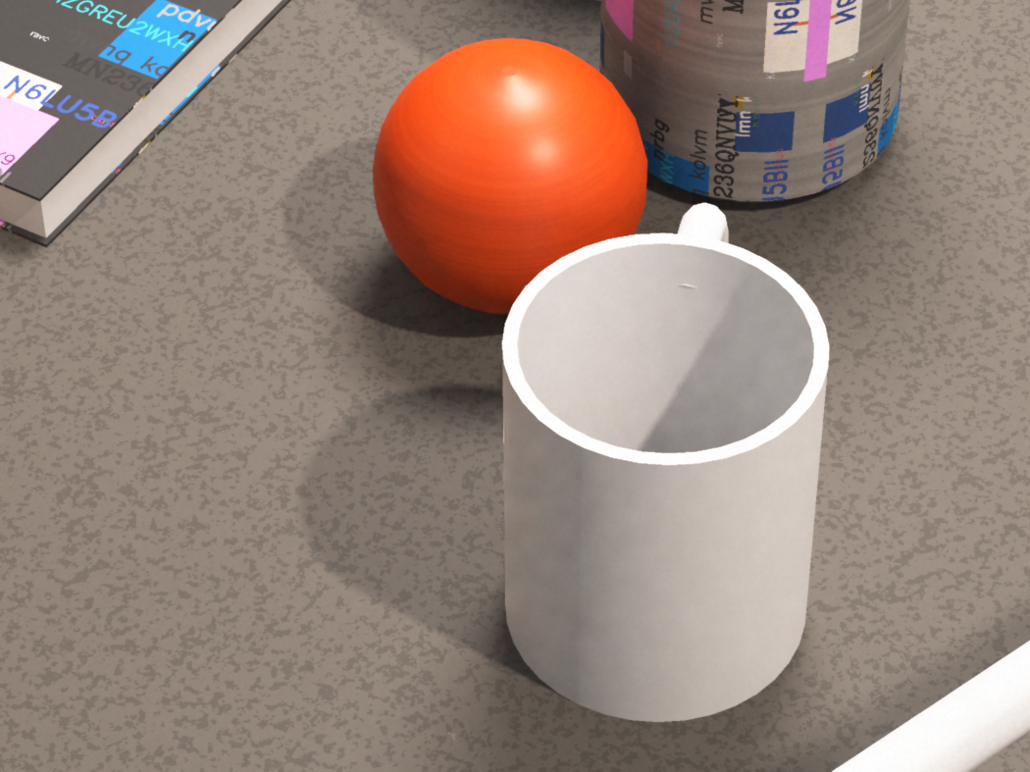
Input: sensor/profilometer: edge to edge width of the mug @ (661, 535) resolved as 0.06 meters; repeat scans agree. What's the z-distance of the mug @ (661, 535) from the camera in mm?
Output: 624 mm.
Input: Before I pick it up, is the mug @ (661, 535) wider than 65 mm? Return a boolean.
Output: False
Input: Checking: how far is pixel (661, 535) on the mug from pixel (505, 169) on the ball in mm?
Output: 111 mm.
